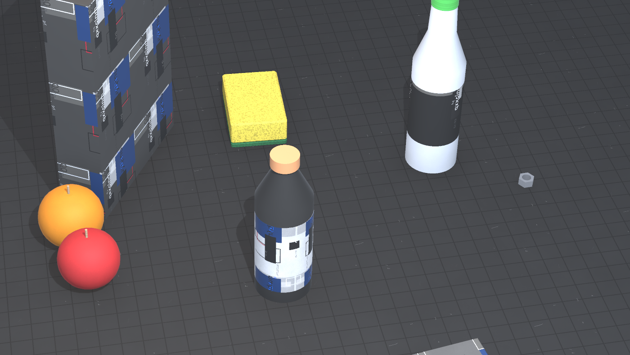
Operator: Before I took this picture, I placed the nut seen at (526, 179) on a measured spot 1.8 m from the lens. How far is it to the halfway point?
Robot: That would be 0.9 m.
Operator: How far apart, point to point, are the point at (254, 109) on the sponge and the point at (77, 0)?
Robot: 0.34 m
